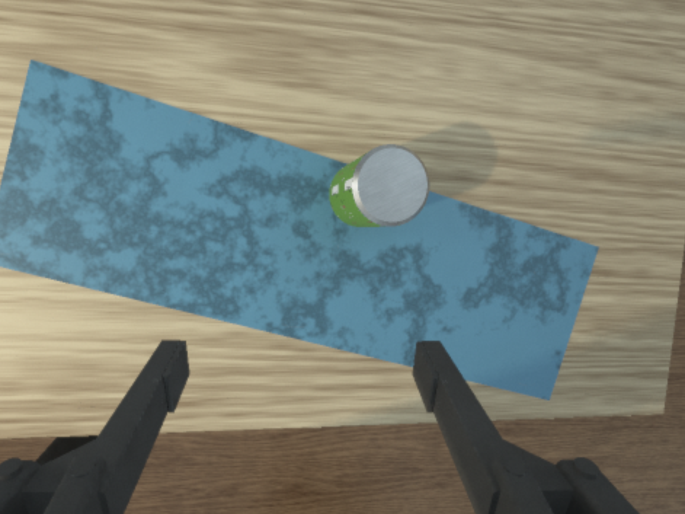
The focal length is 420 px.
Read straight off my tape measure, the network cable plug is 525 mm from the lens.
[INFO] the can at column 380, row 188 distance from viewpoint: 381 mm
